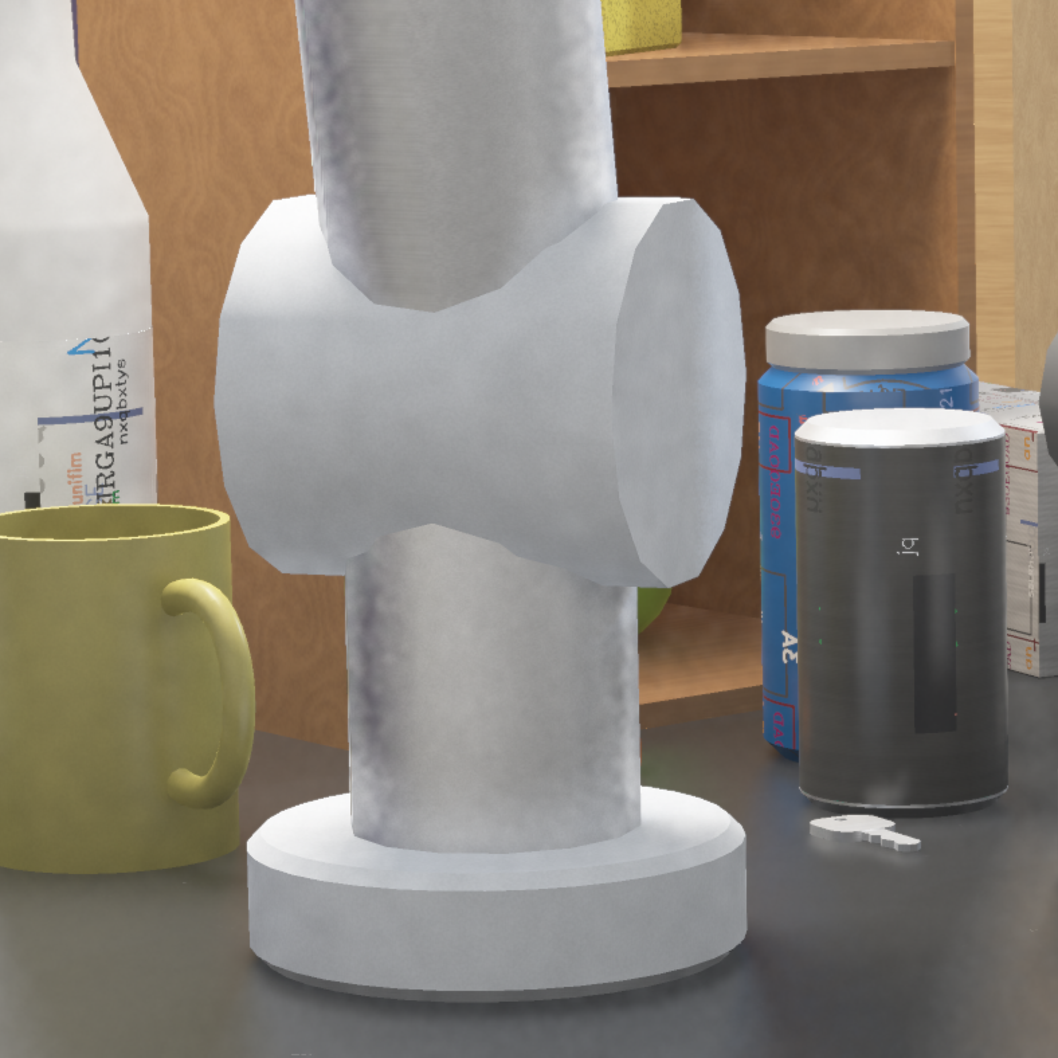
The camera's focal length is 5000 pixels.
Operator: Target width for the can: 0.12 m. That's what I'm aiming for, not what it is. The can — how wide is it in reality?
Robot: About 0.06 m.
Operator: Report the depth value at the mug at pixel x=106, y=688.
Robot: It's roughly 1.49 m from the lens.
